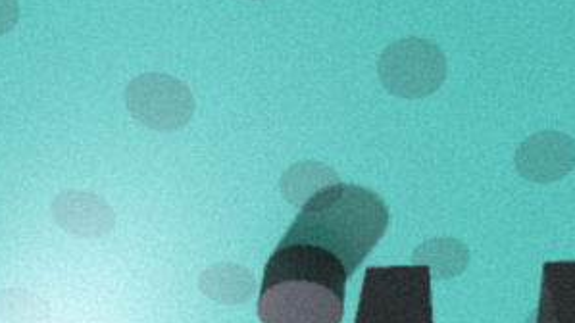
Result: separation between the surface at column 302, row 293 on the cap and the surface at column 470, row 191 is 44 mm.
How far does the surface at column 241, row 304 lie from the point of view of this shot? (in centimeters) 18.8 centimeters
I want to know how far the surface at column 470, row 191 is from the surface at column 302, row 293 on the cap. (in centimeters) 4.4 centimeters
